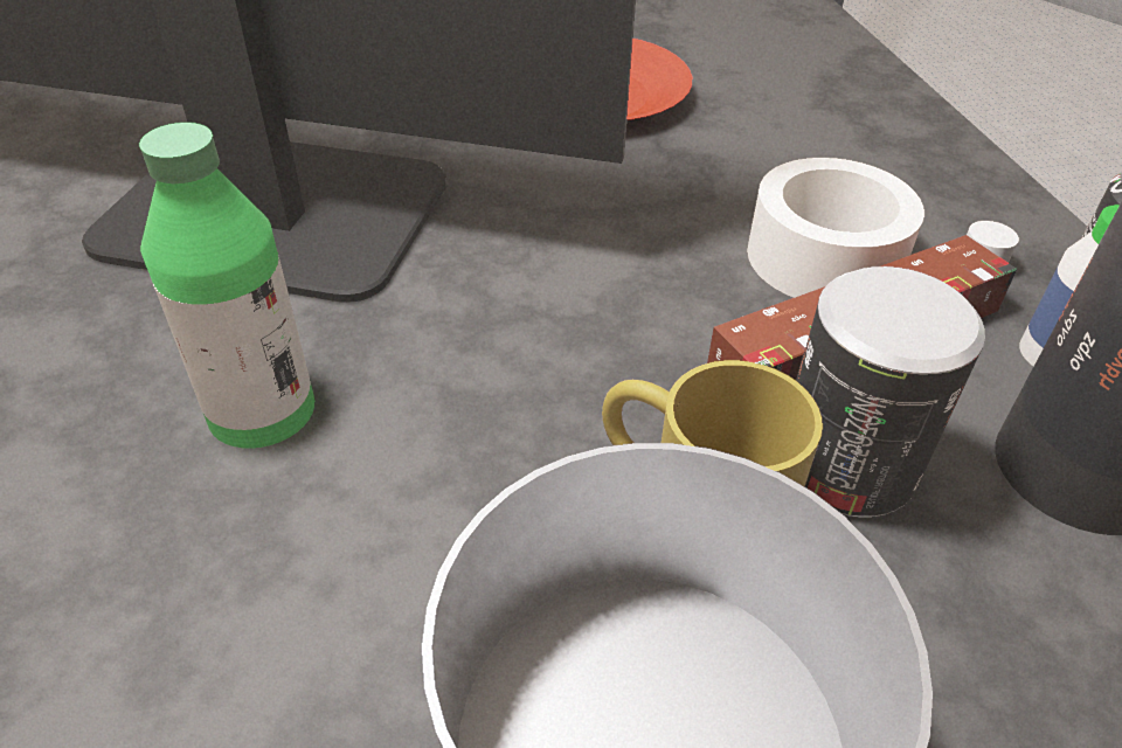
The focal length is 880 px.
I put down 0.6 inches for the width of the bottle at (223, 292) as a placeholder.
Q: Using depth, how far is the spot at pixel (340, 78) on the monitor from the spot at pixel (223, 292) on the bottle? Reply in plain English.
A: roughly 8.1 inches
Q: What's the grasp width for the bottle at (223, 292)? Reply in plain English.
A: 2.3 inches, roughly.
